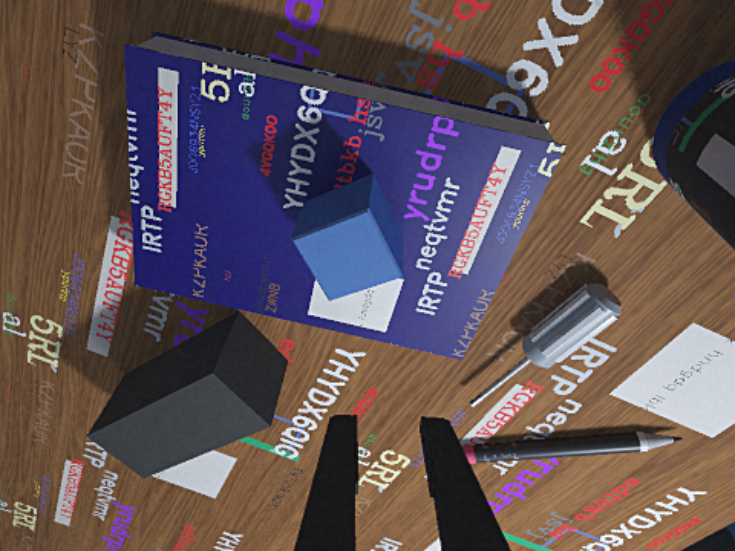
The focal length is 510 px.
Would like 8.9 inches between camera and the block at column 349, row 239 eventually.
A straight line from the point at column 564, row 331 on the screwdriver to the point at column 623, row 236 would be 2.3 inches long.
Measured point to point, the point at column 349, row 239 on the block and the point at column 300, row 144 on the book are 2 inches apart.
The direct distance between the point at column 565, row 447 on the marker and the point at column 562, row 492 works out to 2.7 inches.
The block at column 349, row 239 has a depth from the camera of 8.1 inches.
